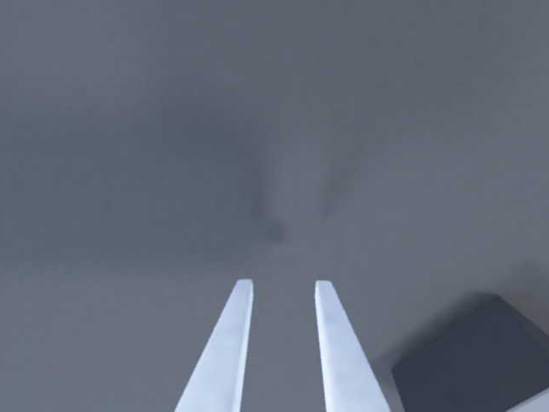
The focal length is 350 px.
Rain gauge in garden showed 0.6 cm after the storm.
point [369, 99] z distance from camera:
12.6 cm
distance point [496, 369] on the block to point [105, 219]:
18 cm
